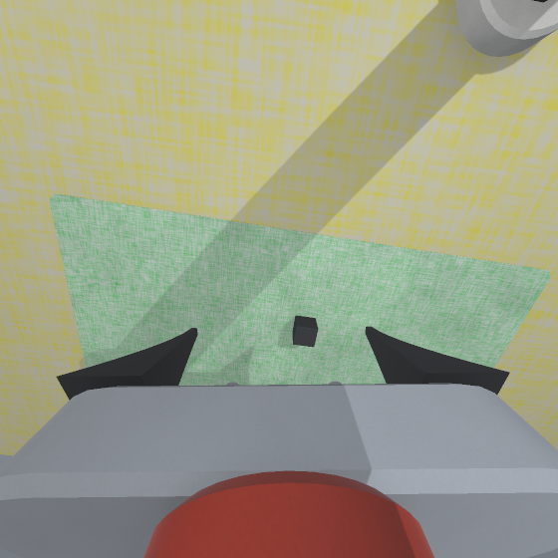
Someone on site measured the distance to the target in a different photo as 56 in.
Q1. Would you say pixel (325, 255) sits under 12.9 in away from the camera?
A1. Yep

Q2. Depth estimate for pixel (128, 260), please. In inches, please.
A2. 9.1

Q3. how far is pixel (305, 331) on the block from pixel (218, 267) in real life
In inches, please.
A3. 4.7

